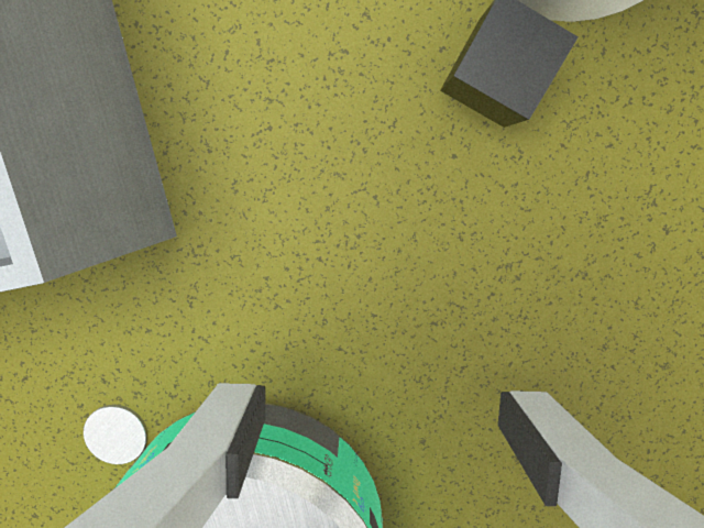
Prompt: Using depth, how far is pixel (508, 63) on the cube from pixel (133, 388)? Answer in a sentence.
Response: The distance from pixel (508, 63) on the cube to pixel (133, 388) is 14 centimeters.

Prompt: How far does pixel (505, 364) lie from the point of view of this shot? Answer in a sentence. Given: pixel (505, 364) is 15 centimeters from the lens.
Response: Pixel (505, 364) has a depth from the camera of 15 centimeters.

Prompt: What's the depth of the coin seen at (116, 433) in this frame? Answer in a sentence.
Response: The coin seen at (116, 433) is at a depth of 16 centimeters.

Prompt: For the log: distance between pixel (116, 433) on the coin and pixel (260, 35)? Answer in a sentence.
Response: Measured point to point, pixel (116, 433) on the coin and pixel (260, 35) are 13 centimeters apart.

